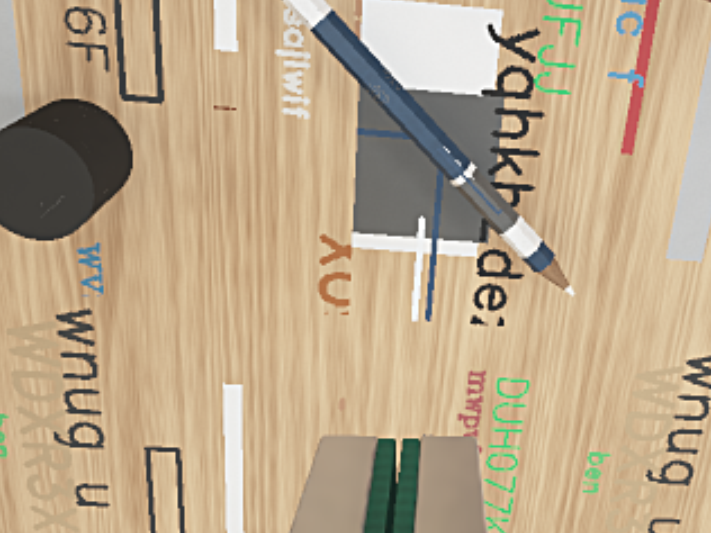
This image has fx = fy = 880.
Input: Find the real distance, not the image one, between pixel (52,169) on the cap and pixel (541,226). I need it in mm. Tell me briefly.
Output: roughly 120 mm
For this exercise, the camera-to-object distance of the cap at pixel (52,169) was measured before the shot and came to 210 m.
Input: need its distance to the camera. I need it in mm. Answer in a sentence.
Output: 210 m can't be right. It looks like about 210 mm.
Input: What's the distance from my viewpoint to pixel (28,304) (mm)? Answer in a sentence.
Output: It's about 258 mm away.
